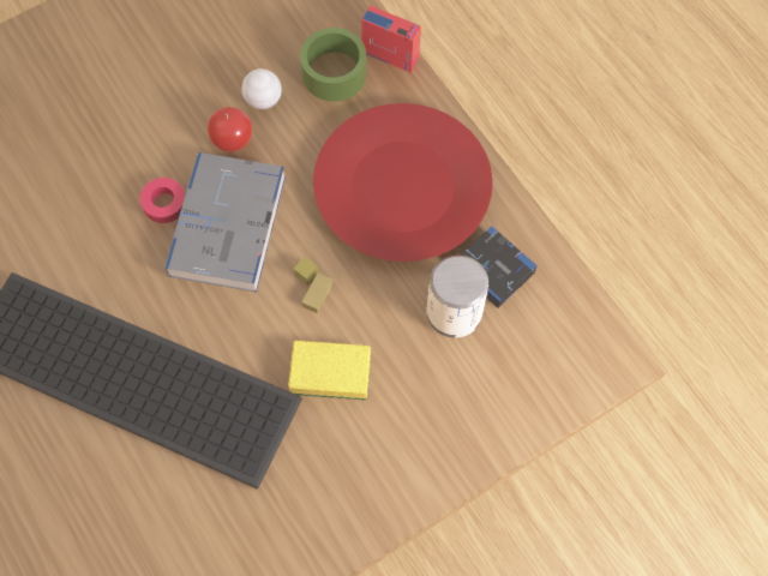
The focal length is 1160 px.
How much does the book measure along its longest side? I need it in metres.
0.18
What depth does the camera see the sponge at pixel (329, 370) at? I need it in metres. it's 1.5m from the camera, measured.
1.5
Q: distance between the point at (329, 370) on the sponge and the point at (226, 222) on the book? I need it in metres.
0.26
